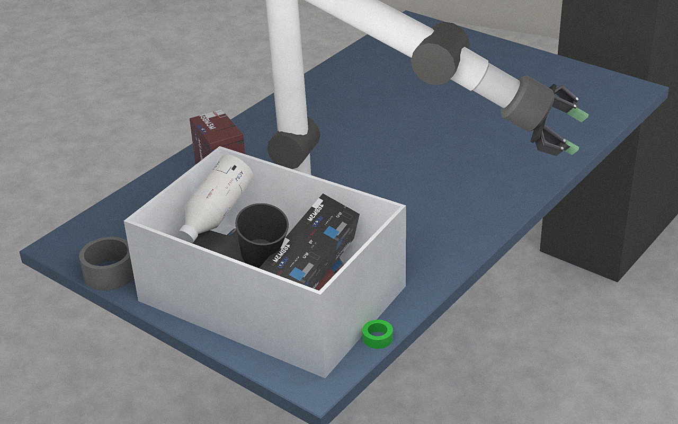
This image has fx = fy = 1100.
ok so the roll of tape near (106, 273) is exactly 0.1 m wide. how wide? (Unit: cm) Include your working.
Actual size = 10.0 cm (from the question)
No estimate is needed, so the answer is 10.0 cm.
